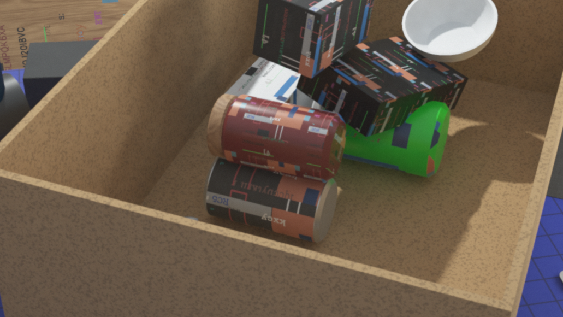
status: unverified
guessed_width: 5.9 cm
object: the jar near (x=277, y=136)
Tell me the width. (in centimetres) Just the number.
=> 6.6
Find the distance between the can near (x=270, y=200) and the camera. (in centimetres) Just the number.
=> 98.3
